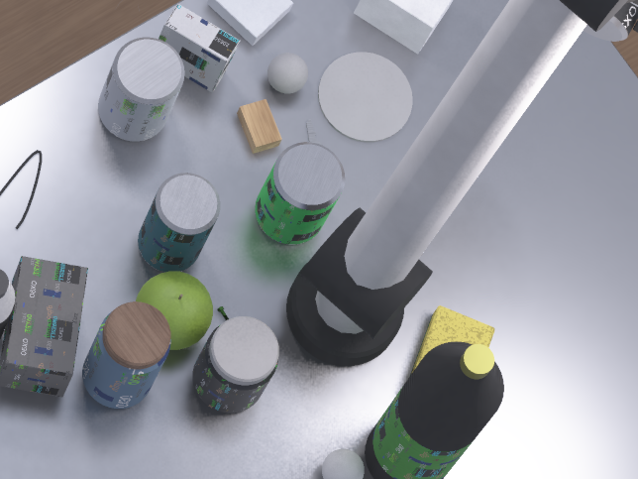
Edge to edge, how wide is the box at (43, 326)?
0.07 m
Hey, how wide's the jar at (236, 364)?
0.07 m
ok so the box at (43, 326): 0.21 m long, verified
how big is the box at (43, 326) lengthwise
0.21 m
